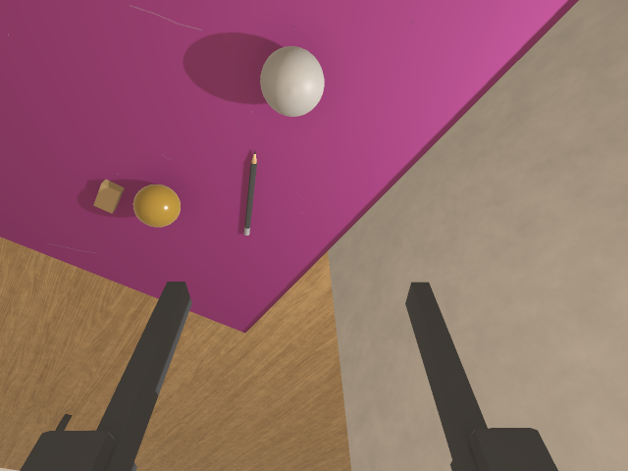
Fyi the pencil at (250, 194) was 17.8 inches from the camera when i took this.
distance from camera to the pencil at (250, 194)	17.8 inches
